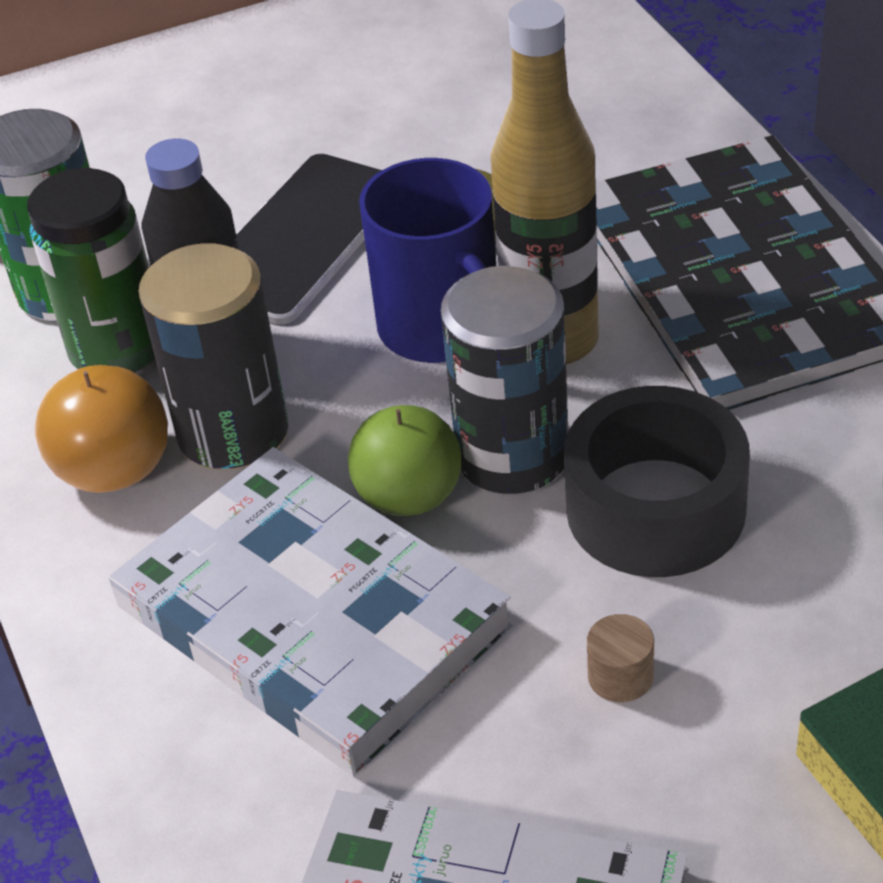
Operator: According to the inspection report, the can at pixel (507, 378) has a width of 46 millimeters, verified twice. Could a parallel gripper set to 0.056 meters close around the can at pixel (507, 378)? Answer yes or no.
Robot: yes
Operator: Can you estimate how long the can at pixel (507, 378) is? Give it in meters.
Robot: The true length of the can at pixel (507, 378), not its pixel size, is 0.095 meters.
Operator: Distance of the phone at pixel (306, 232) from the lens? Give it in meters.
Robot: The depth of the phone at pixel (306, 232) is 0.861 meters.
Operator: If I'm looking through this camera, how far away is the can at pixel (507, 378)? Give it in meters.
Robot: The depth of the can at pixel (507, 378) is 0.698 meters.
